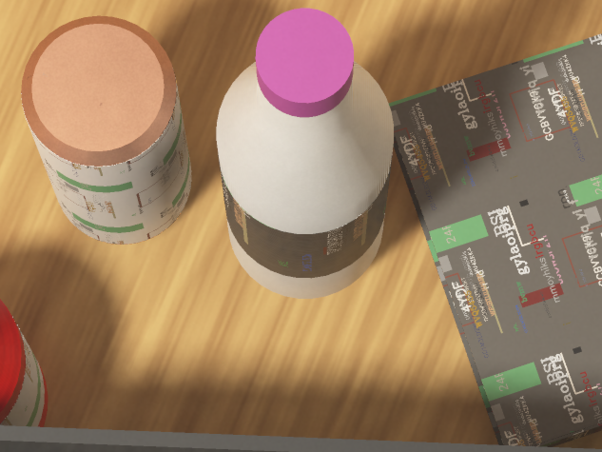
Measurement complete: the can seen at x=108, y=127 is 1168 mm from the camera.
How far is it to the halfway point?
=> 584 mm
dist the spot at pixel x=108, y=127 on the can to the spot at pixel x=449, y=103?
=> about 216 mm
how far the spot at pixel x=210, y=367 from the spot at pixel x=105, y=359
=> about 51 mm
